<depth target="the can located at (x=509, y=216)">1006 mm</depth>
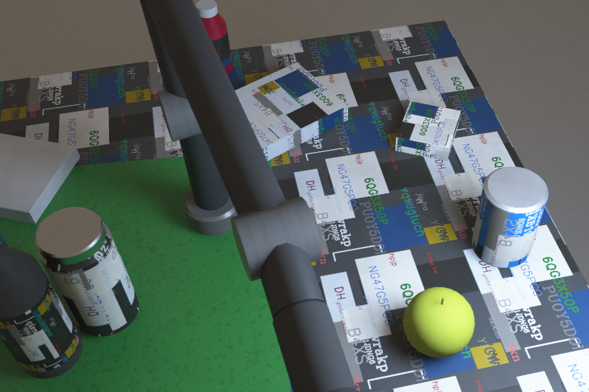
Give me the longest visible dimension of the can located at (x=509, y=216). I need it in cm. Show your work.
Depth = 100.6 cm (given)
Edge pixels: (498, 267), (520, 167)
Size in the image = √((520 - 498)² + (267 - 167)²) = 102 px
Focal length ≈ 710 px
Actual size = depth × size in the image / focal length = 100.6 × 102 / 710 = 14.5 cm
